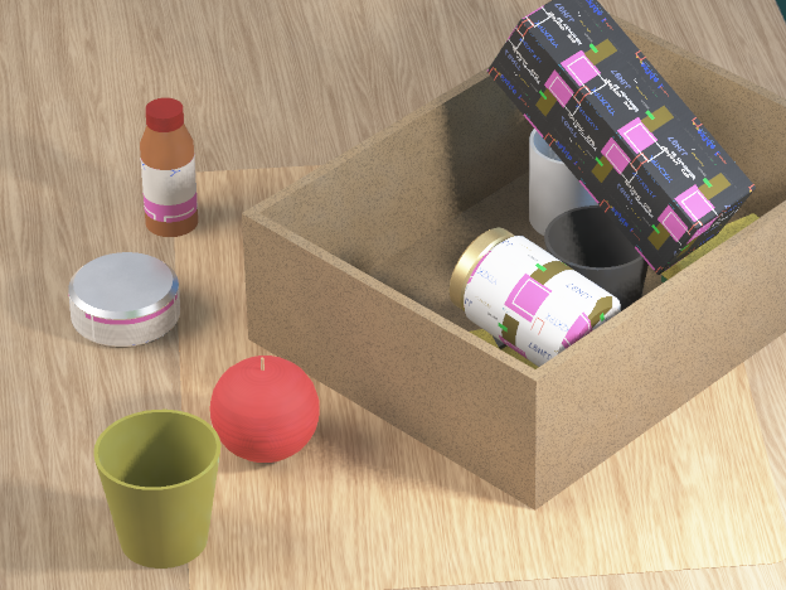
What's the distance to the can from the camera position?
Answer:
~268 centimeters
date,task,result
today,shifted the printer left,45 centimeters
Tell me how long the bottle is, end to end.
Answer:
~12 centimeters
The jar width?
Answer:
~7 centimeters
